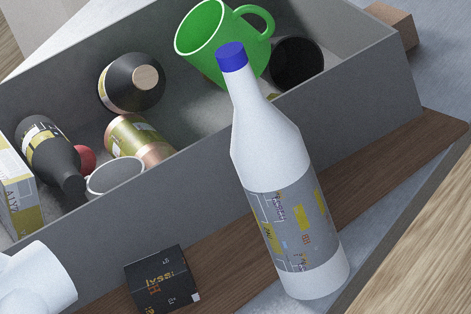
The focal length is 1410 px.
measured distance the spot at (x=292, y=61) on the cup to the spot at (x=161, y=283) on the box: 0.47 m
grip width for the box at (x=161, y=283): 0.07 m
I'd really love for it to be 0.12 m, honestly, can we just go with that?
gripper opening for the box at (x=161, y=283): 0.07 m
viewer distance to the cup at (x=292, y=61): 1.91 m
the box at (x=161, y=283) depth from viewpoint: 1.57 m
